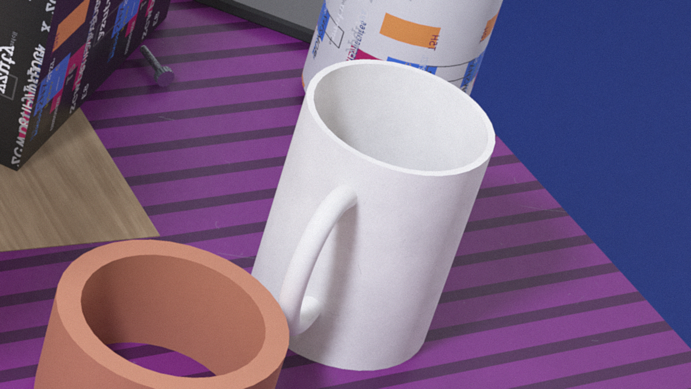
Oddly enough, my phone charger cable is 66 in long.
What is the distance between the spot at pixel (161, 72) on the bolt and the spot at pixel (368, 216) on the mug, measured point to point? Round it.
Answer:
9 in
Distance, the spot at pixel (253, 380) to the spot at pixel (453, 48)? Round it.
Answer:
11 in
